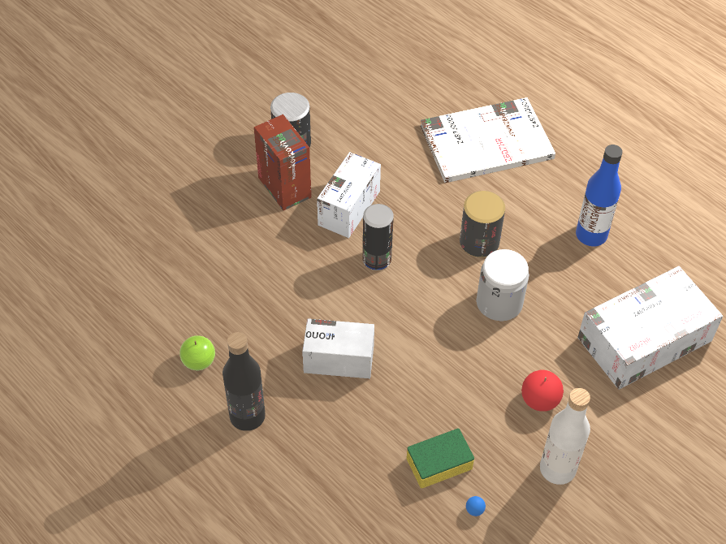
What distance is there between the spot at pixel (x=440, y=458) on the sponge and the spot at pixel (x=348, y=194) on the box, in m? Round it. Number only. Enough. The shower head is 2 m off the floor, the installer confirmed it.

0.5

